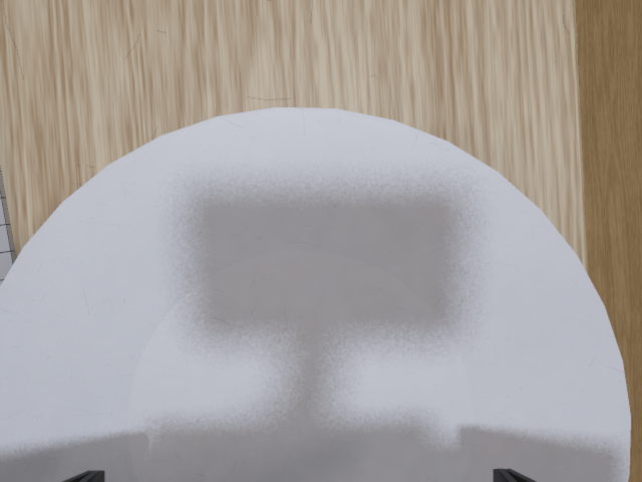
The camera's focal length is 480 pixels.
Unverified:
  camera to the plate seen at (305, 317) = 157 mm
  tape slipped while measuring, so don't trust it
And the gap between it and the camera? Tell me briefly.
166 mm, roughly.

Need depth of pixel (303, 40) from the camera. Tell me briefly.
Depth: 170 mm.

